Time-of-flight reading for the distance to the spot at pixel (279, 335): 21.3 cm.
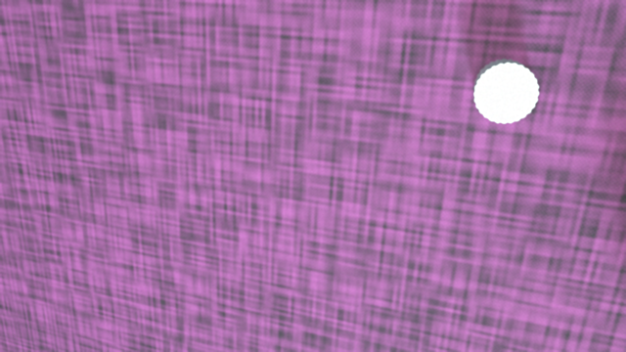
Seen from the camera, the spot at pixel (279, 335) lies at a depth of 21.3 cm.
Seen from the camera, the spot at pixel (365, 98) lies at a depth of 17 cm.
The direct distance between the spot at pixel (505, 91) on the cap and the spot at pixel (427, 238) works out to 6.2 cm.
